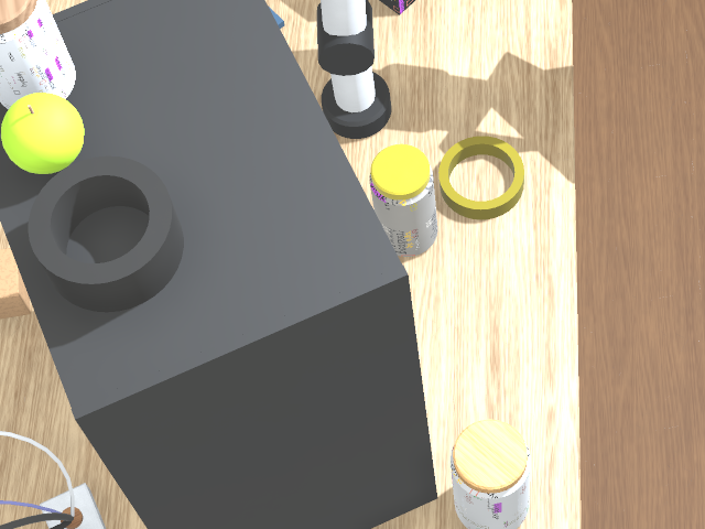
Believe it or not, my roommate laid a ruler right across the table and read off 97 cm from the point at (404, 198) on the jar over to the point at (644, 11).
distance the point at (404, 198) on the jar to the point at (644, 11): 97 cm
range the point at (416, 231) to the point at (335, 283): 44 cm
